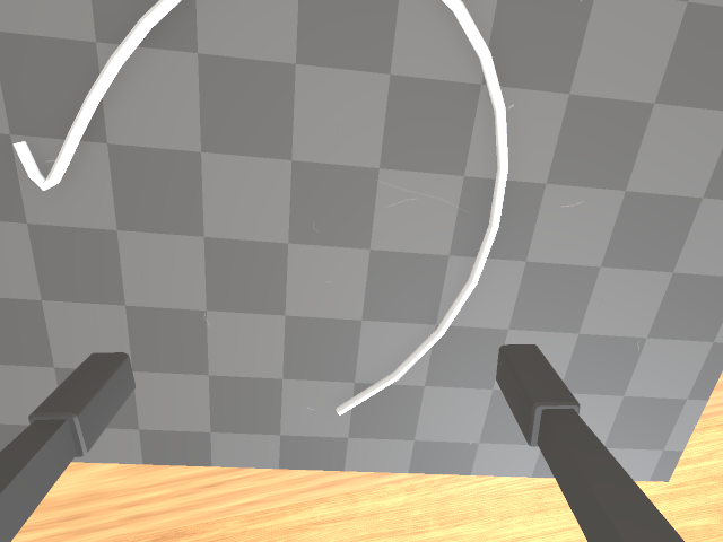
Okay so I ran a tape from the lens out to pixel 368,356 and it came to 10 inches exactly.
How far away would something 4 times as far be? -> That comes to 40 inches.
